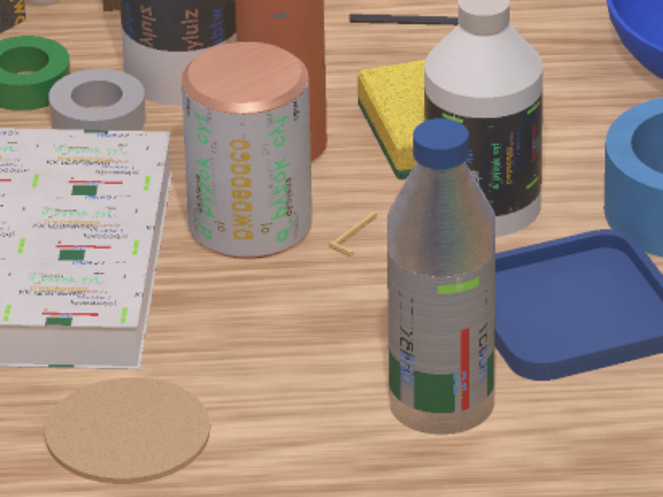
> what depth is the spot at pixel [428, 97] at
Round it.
Around 2.4 m.
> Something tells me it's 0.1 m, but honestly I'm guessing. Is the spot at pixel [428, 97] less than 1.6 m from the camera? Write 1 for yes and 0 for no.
0
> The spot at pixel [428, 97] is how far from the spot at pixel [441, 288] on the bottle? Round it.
Around 0.2 m.
